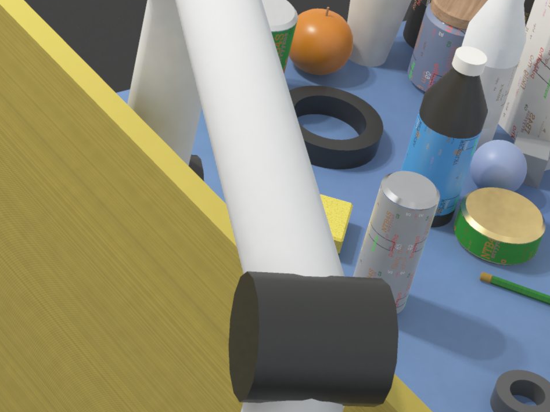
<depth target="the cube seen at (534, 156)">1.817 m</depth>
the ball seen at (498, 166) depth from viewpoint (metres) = 1.774
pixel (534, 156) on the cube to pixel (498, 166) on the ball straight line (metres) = 0.061
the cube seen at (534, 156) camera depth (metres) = 1.817
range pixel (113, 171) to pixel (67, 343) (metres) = 0.182
